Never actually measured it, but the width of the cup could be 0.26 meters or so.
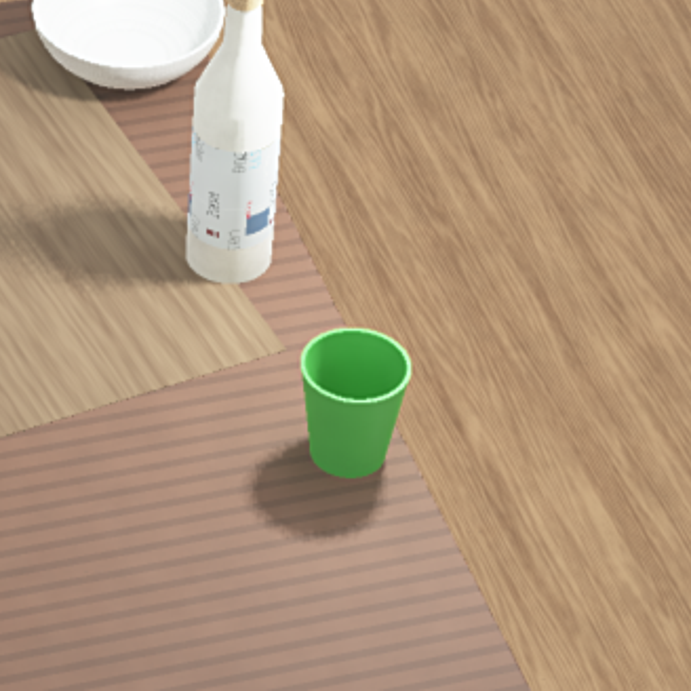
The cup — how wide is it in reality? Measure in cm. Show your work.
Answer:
Distance ~ 305.3 cm
Endpoints: (306, 403), (401, 403)
Apparent size = 401 - 306 = 95 px
Focal length ~ 3710 px
True size = distance * apparent size / focal length = 305.3 * 95 / 3710 = 7.8 cm
